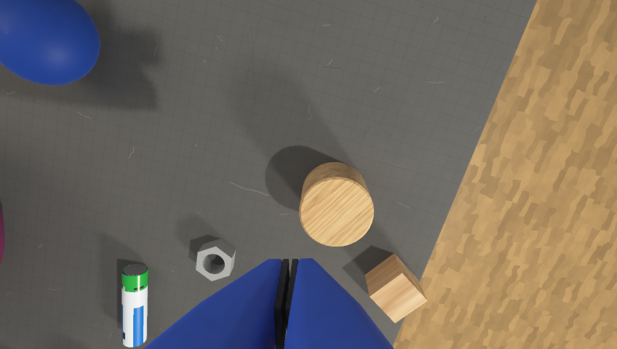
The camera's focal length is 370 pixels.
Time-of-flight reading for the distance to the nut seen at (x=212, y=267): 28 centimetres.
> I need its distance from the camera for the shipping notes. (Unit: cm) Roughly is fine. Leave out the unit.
28
